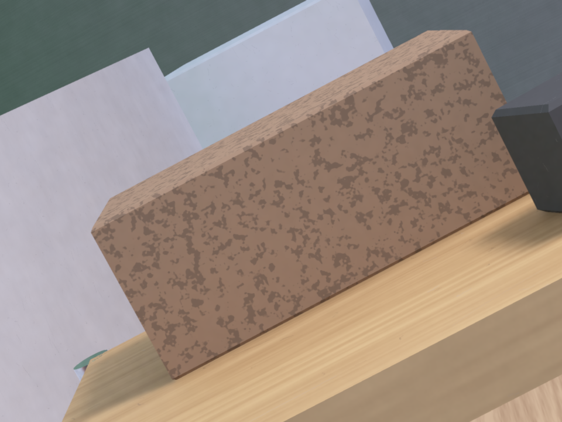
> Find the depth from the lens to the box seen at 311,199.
31.6 cm.
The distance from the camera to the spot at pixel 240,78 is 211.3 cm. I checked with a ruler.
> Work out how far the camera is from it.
211.3 cm.
